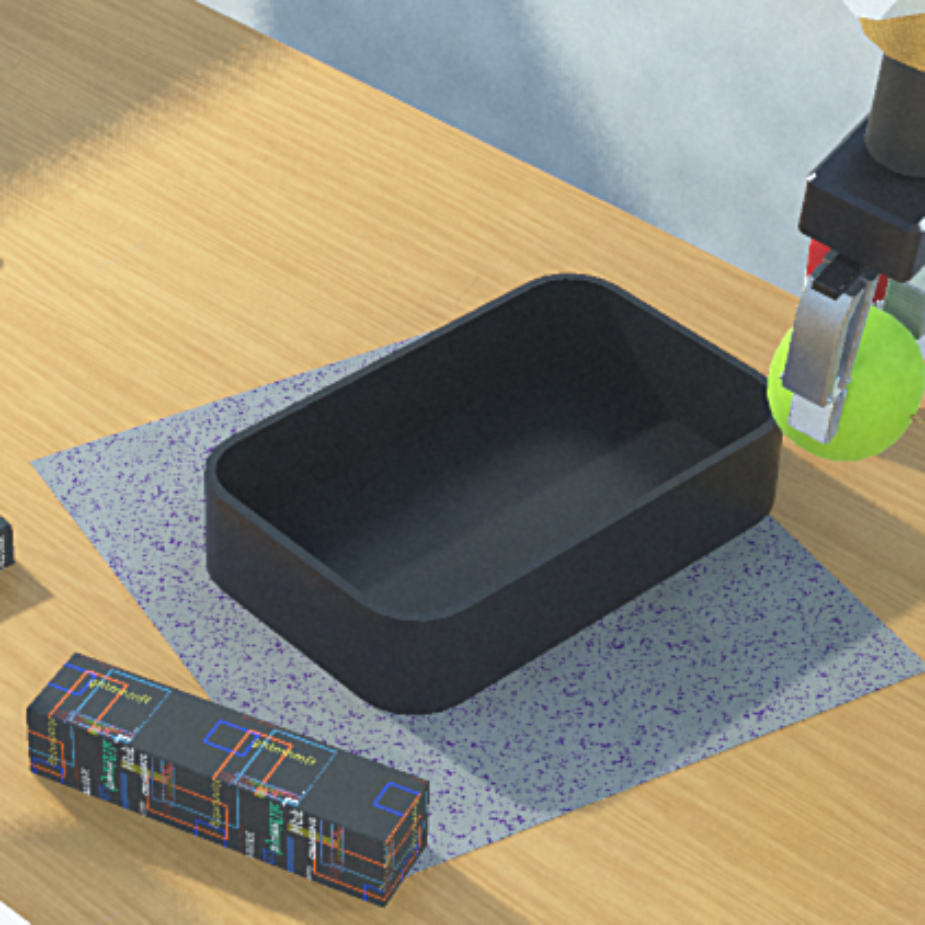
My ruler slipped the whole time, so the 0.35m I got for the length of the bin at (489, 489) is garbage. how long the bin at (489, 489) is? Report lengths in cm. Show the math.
Distance from the camera ≈ 158.9 cm
Edge pixels: (255, 617), (743, 361)
Apparent size = √((743 - 255)² + (617 - 361)²) = 551 px
Focal length ≈ 3130 px
Physical size = distance from the camera × apparent size / focal length = 158.9 × 551 / 3130 = 28.0 cm
